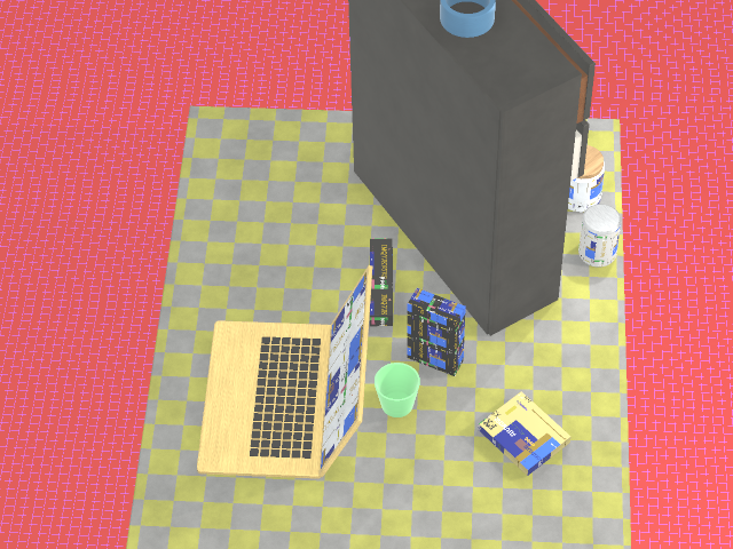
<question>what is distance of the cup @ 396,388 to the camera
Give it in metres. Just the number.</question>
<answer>3.68</answer>
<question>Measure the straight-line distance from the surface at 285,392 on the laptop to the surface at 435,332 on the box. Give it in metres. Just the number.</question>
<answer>0.3</answer>
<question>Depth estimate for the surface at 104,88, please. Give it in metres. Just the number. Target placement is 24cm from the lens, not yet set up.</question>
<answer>5.36</answer>
